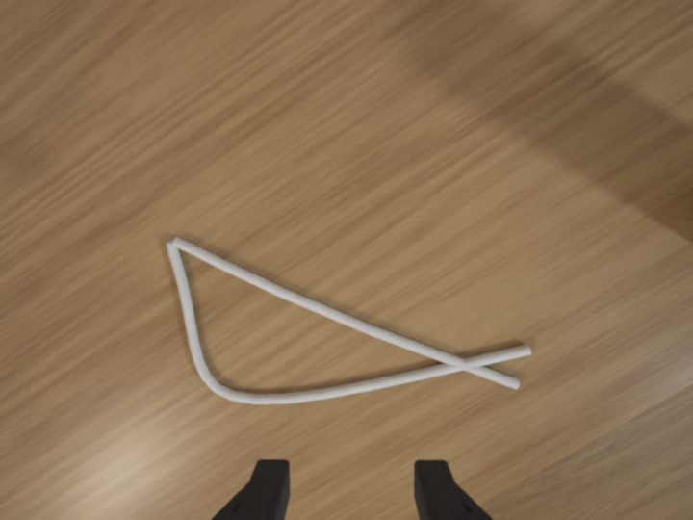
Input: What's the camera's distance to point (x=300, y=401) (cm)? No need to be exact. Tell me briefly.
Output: 27 cm.
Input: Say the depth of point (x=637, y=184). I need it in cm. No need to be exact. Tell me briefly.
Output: Approximately 25 cm.
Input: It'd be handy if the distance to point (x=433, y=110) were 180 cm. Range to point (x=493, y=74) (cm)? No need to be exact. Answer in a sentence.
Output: It's about 25 cm away.
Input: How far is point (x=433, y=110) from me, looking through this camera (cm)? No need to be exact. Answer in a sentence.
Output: It's about 25 cm away.
